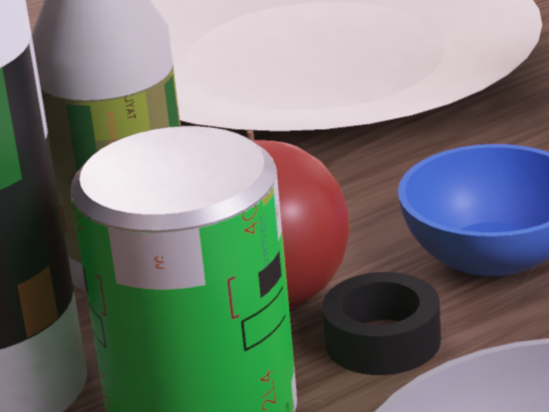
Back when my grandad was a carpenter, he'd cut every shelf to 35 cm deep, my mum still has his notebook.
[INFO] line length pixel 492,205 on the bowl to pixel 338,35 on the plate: 22.7 cm
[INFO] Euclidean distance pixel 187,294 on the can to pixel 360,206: 21.9 cm
